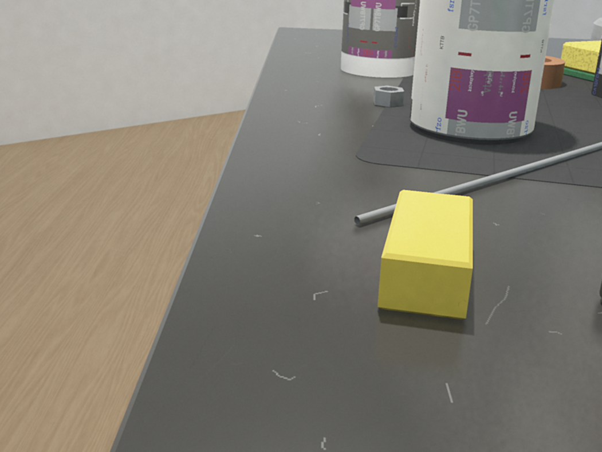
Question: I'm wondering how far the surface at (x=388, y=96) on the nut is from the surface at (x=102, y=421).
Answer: roughly 118.9 centimetres

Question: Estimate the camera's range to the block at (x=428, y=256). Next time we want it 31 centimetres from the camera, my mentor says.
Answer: roughly 20.9 centimetres

